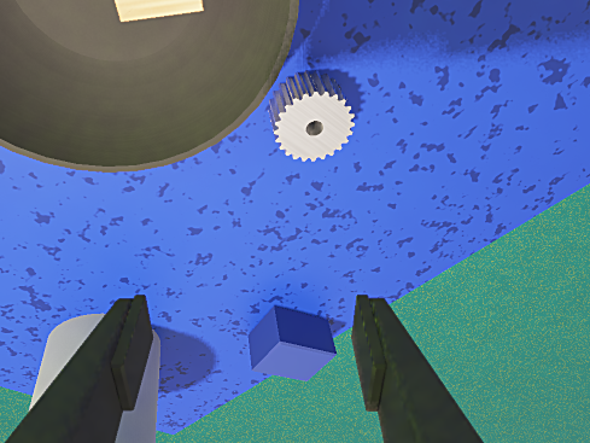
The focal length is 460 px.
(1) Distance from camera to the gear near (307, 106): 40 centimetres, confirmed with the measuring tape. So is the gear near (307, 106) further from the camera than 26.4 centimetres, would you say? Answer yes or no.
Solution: Yes.
